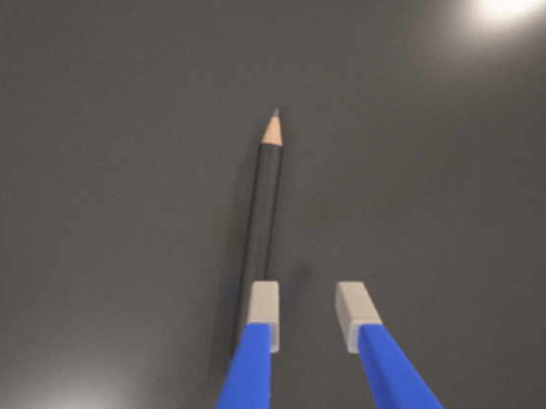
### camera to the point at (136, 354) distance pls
About 137 mm.

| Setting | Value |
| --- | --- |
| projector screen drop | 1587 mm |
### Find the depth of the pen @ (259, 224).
About 136 mm.

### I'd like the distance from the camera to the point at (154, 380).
About 137 mm.

